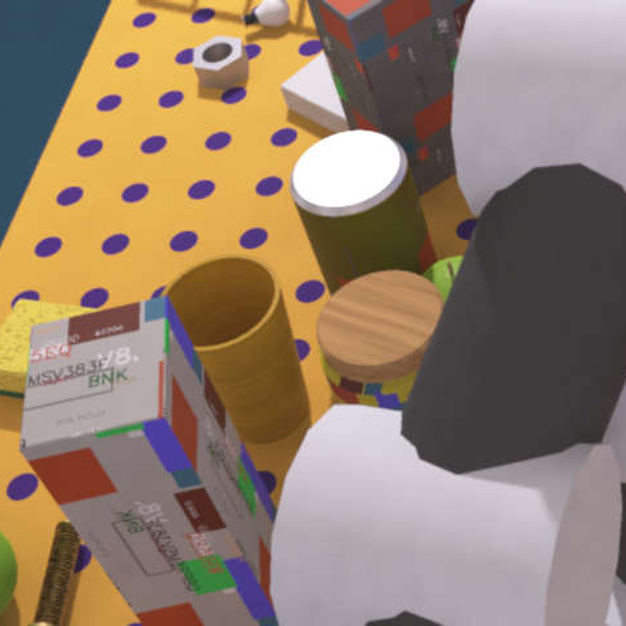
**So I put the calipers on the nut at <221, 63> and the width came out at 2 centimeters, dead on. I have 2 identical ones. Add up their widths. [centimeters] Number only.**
4

